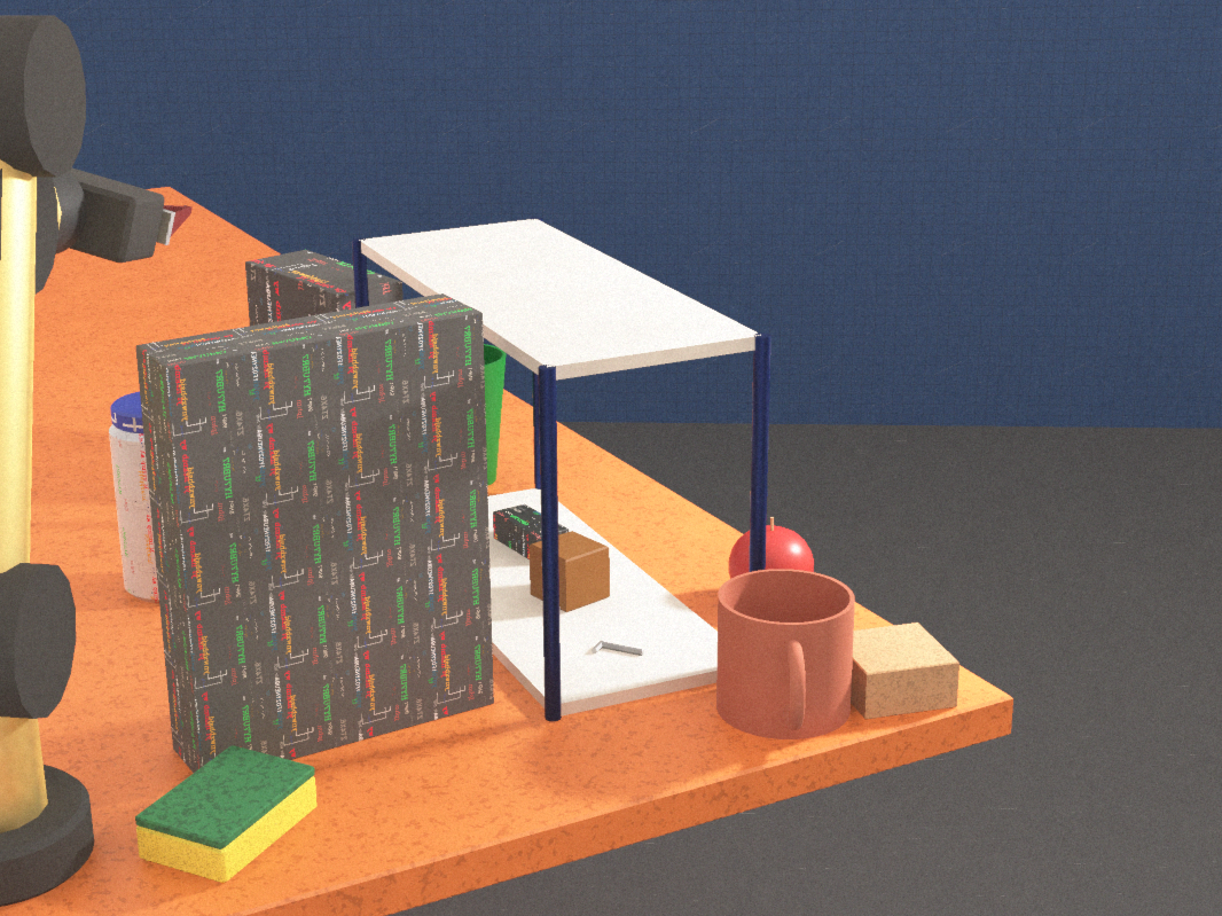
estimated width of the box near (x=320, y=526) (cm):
21.6
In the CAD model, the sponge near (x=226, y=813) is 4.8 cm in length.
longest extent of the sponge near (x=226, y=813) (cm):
4.8
